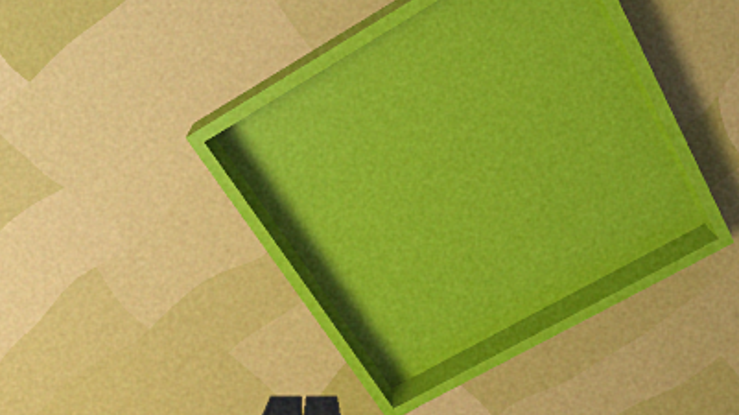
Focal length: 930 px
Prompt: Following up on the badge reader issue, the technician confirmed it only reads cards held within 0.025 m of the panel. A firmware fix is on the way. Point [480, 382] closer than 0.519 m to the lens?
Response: yep

